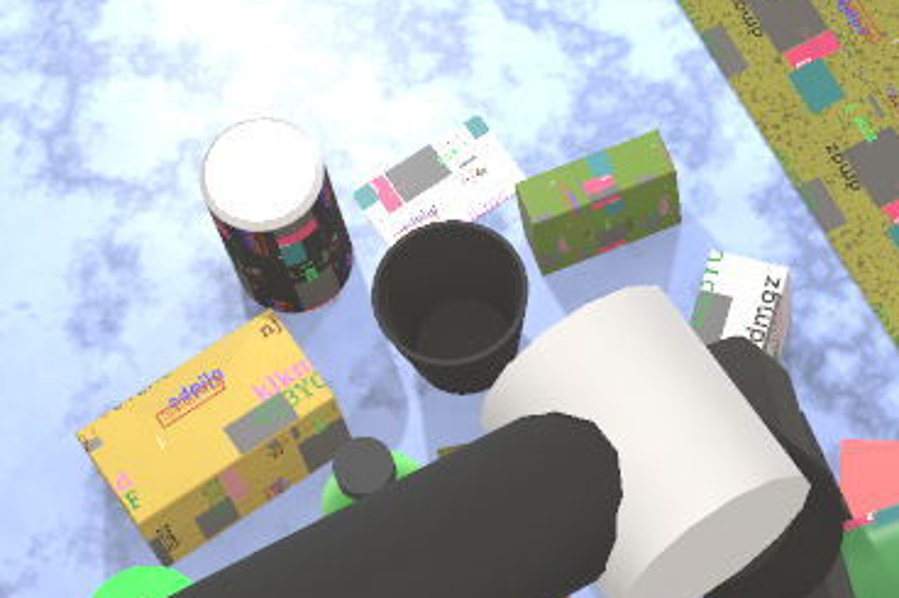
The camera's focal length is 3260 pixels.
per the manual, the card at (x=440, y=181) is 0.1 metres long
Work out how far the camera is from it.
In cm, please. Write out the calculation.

True span ~ 10.0 cm, as given
Edges: (377, 228), (503, 149)
Span in the image = sqrt((503 - 377)**2 + (228 - 149)**2) = 149 px
Depth = focal length * true span / span in the image = 3260 * 10.0 / 149 = 218.8 cm
